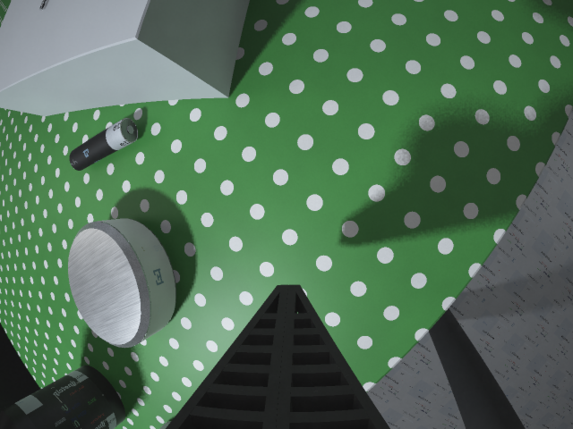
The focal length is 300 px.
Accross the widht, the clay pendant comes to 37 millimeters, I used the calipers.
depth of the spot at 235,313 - 174 millimeters
